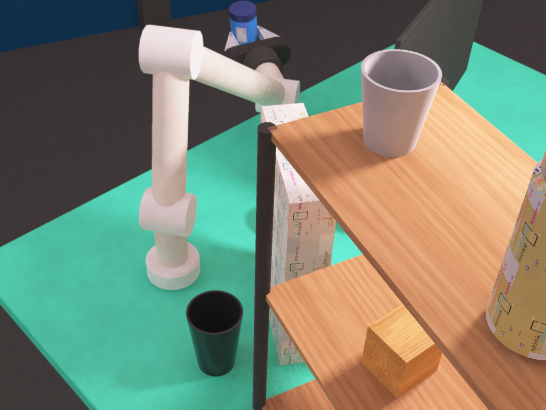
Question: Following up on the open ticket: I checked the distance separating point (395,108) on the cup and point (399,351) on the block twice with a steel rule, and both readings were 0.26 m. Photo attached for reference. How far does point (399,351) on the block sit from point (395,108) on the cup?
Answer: 0.26 m

